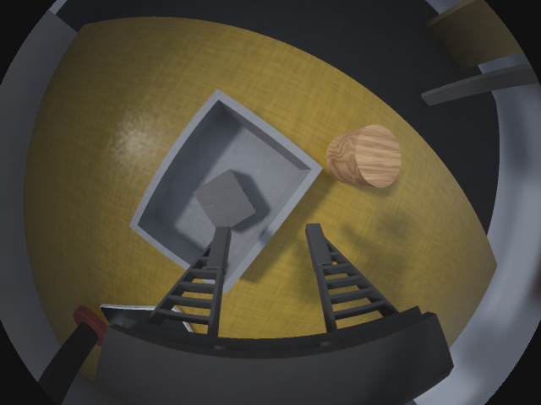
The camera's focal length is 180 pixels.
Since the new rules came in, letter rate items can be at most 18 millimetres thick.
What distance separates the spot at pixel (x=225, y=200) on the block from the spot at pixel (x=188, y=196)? approx. 44 millimetres
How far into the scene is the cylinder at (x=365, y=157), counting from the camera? approx. 126 millimetres
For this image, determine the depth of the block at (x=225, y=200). approx. 148 millimetres
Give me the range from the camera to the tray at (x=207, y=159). approx. 160 millimetres
